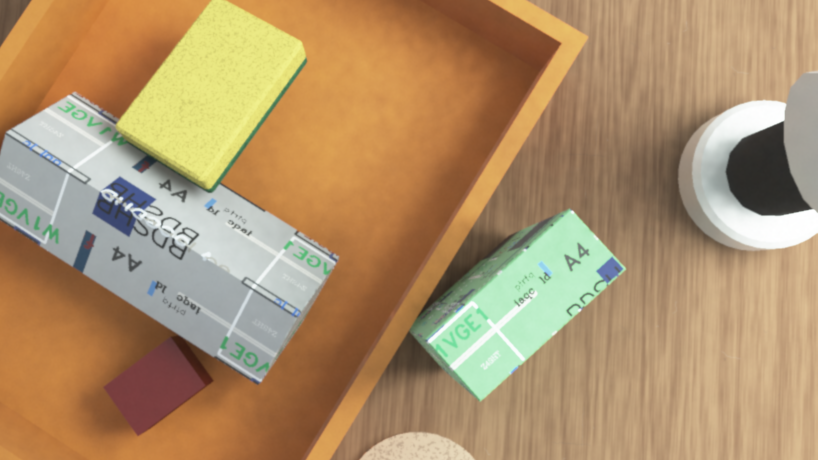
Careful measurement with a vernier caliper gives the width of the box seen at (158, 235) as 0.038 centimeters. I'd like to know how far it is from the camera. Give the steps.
0.038 centimeters can't be right, so I'll go by the picture.
Physical span ≈ 8.1 cm
Opposite edges: (113, 292), (184, 179)
Apparent span = √((184 − 113)² + (292 − 179)²) = 133 px
Focal length ≈ 950 px
Distance from the camera = focal length × physical span / apparent span = 950 × 8.1 / 133 = 57.9 cm
